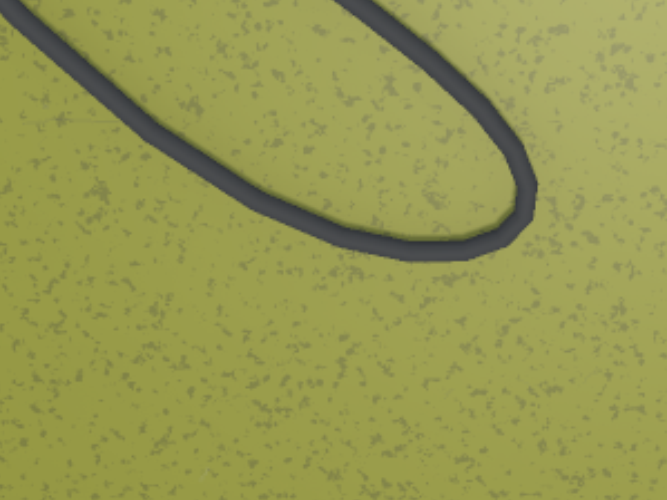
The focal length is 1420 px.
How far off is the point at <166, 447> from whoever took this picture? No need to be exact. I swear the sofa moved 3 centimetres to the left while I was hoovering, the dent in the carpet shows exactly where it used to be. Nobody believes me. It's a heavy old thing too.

Its depth is about 50 centimetres.

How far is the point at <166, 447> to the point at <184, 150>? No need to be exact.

The distance is about 12 centimetres.

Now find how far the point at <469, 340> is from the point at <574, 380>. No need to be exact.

I get 4 centimetres.

